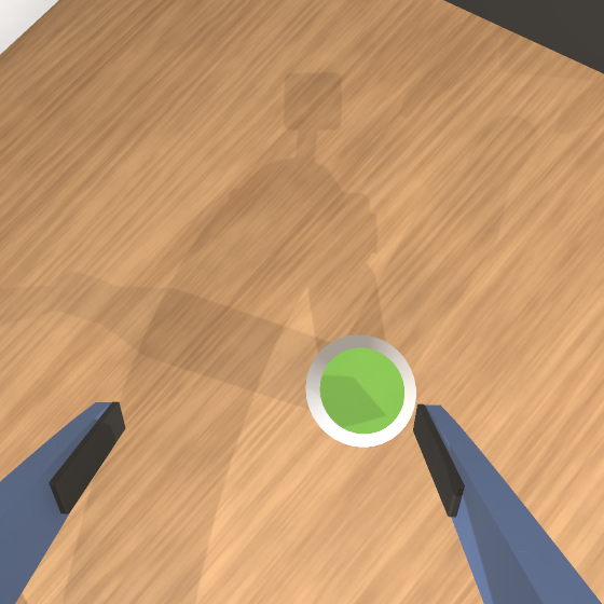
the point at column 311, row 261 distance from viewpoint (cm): 29
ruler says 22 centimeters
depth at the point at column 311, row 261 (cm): 22
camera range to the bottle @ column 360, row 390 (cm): 9
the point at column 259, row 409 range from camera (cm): 20
